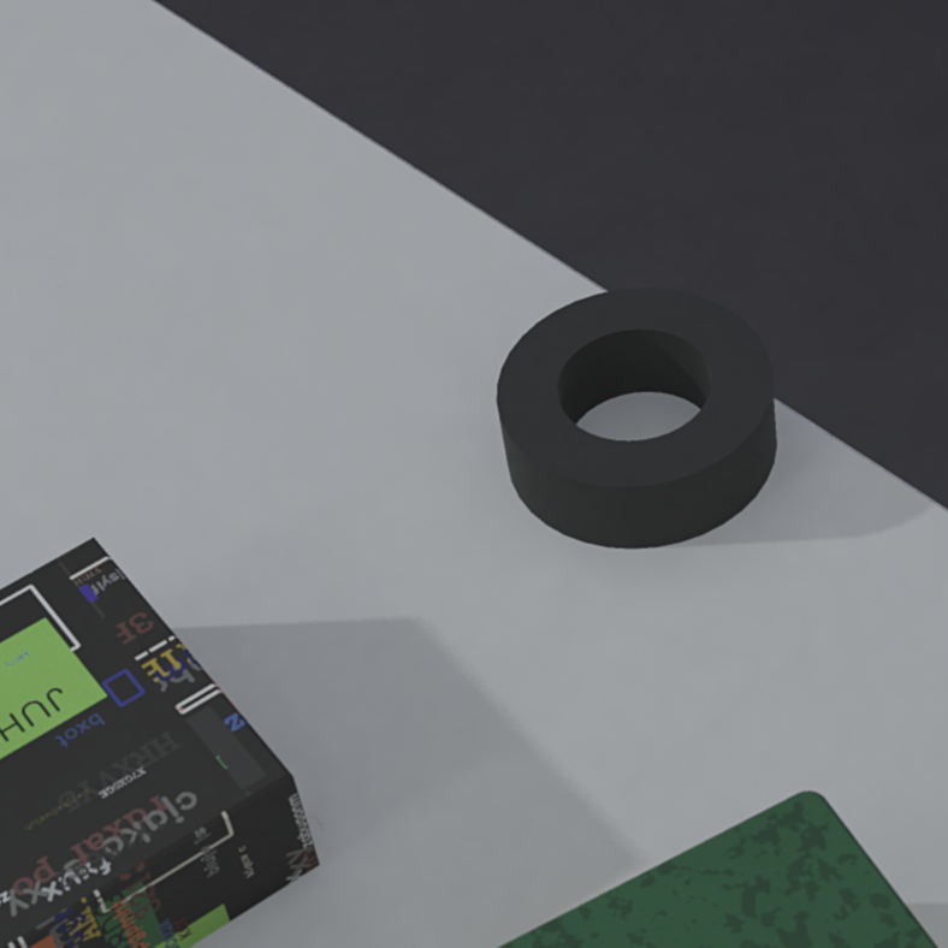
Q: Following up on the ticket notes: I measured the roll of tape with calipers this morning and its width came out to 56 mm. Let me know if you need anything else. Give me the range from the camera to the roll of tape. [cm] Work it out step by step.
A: Physical span = 5.6 cm, as given
Opposite edges: (501, 428), (773, 408)
Apparent span = sqrt((773 - 501)^2 + (428 - 408)^2) = 273 px
Focal length ≈ 2740 px
Depth = focal length * physical span / apparent span = 2740 * 5.6 / 273 = 56.2 cm
